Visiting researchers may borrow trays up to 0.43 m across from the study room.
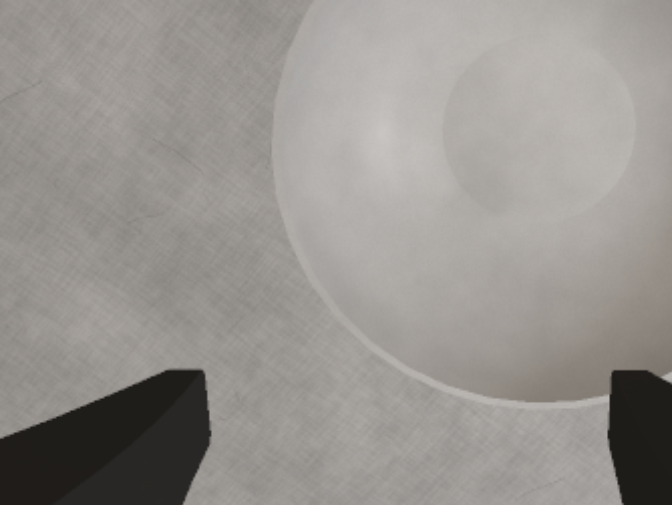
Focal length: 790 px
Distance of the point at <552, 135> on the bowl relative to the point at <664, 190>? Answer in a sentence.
A straight line from the point at <552, 135> on the bowl to the point at <664, 190> would be 0.052 m long.
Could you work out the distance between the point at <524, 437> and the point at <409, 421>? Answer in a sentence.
The direct distance between the point at <524, 437> and the point at <409, 421> works out to 0.054 m.
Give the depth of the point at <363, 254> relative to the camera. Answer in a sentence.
The point at <363, 254> is at a depth of 0.312 m.
